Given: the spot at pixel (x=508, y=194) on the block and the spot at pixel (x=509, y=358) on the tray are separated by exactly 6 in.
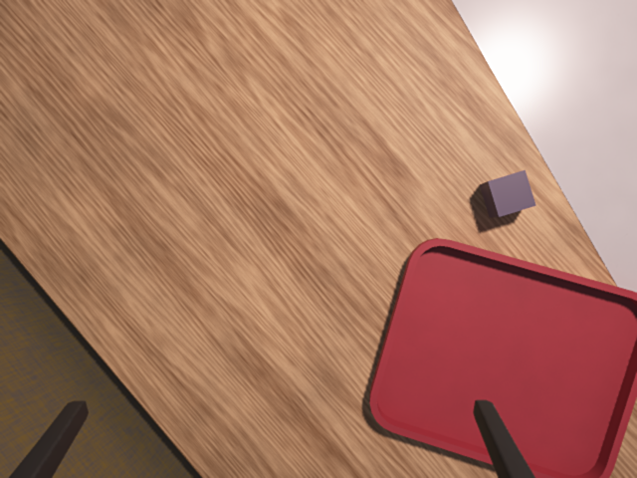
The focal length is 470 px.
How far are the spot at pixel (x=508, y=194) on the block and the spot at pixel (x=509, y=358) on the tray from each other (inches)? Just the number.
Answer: 6
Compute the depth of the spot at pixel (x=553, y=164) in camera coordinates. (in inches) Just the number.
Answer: 17
